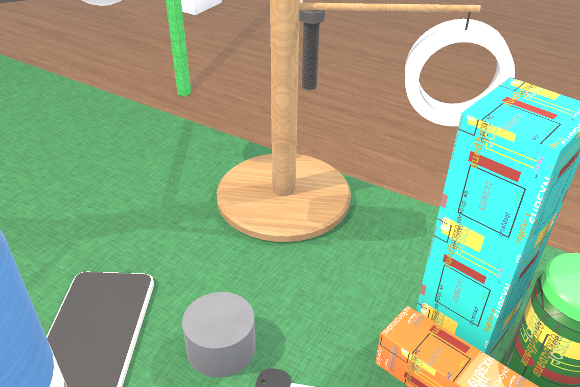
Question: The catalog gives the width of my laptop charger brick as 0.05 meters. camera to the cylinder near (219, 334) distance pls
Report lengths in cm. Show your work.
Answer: Actual span ≈ 5.6 cm
Endpoints: (184, 336), (254, 332)
Span in the image = √((254 - 184)² + (336 - 332)²) = 70 px
Focal length ≈ 560 px
Depth = focal length · actual span / span in the image = 560 · 5.6 / 70 = 44.8 cm
